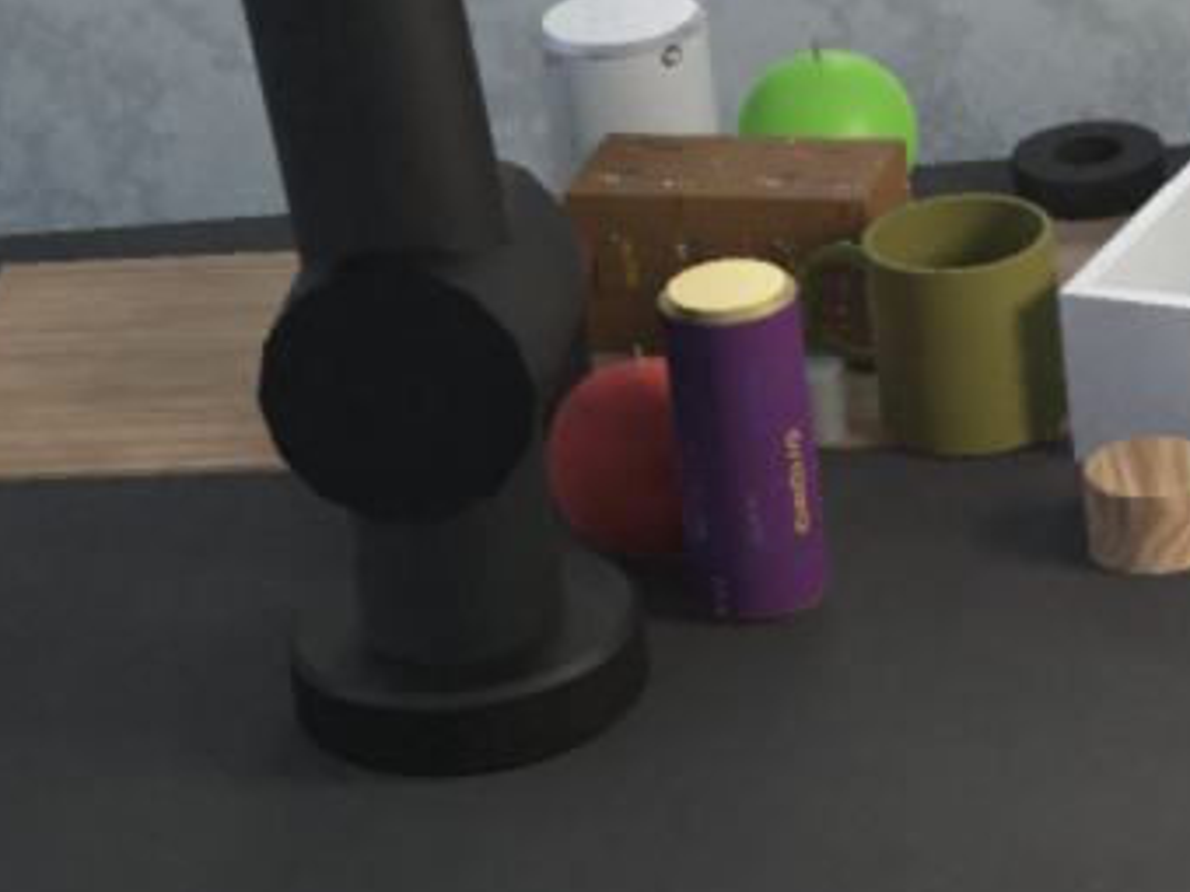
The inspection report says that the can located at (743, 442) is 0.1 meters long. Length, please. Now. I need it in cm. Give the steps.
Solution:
Real size = 10.0 cm, as given
There's nothing to calculate: the length is 10.0 cm.
